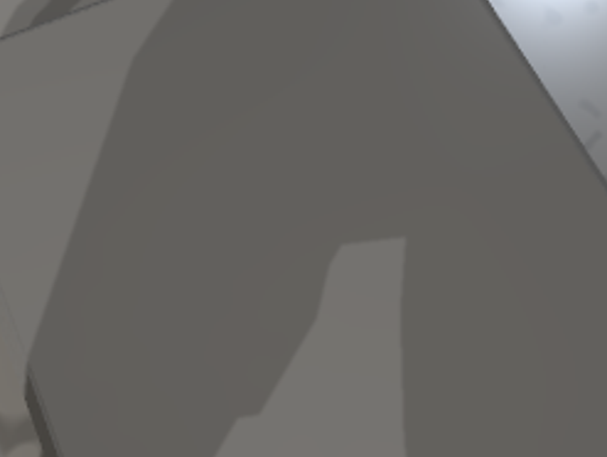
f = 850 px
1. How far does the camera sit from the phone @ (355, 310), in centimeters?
9.6
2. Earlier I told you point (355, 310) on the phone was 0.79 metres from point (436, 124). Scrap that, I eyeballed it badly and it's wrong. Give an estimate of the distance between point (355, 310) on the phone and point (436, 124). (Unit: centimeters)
2.5
